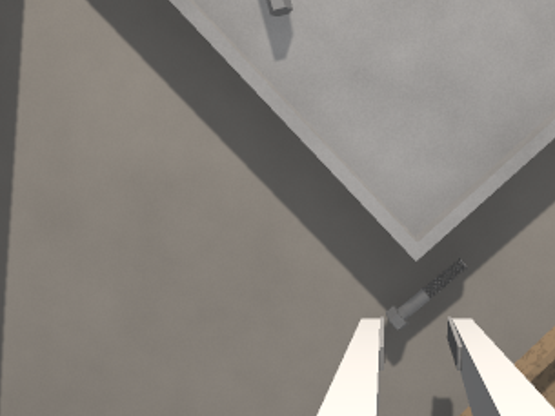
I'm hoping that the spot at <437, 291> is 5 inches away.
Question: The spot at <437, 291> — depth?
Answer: ~5.7 inches.

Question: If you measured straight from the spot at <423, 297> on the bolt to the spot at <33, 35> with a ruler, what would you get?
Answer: ~6.5 inches.

